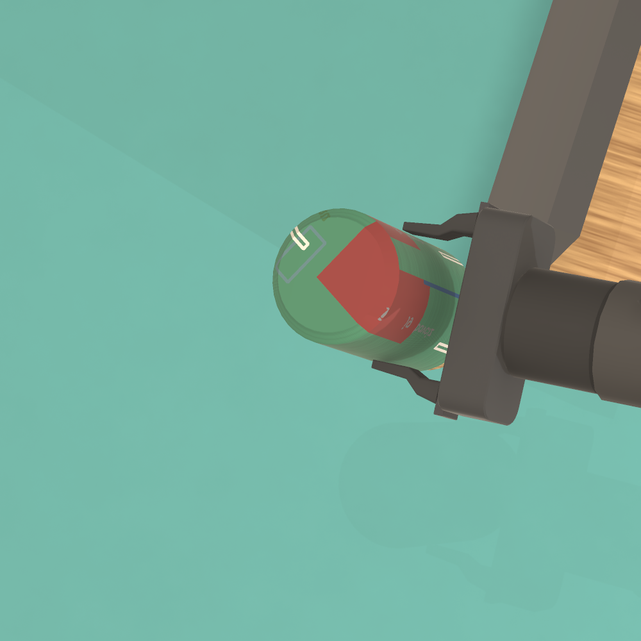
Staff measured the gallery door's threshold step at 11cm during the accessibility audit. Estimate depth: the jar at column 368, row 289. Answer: 135cm
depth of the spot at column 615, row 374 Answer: 134cm
